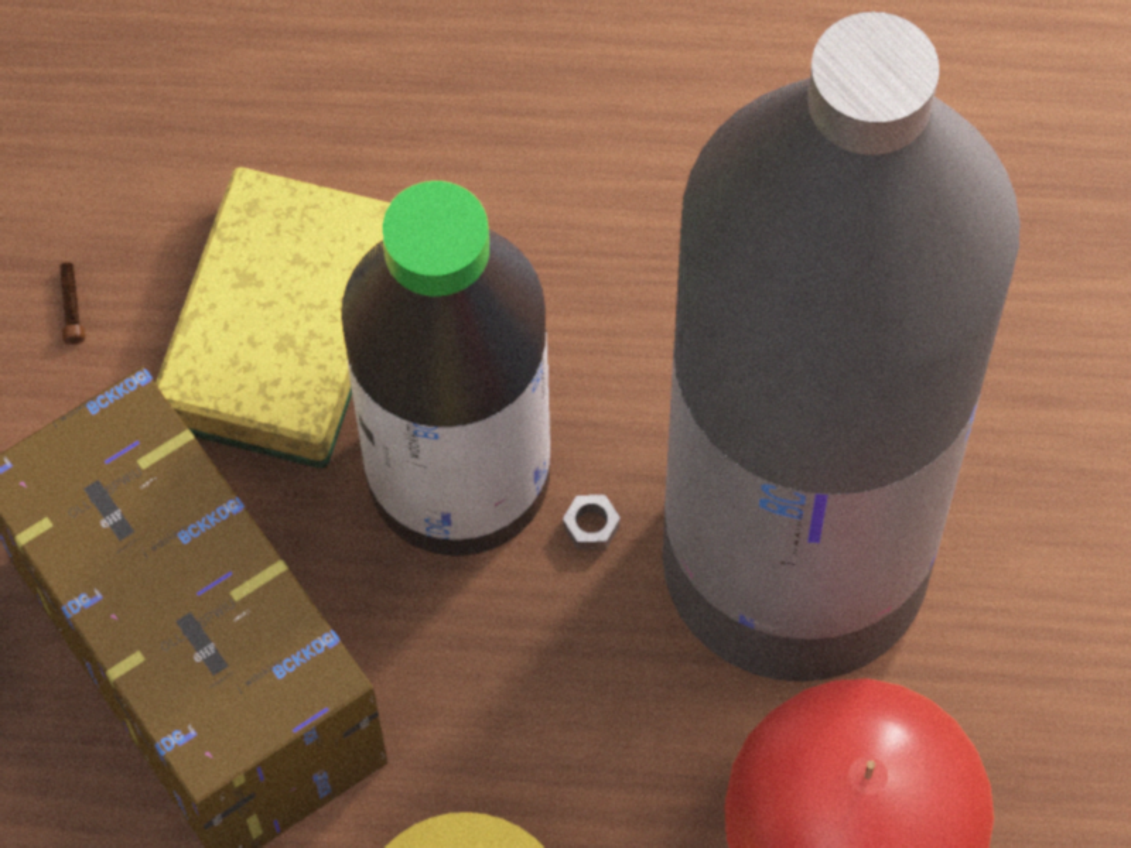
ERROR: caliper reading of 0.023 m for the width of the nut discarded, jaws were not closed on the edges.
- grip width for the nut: 0.018 m
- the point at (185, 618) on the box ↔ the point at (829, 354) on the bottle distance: 0.245 m
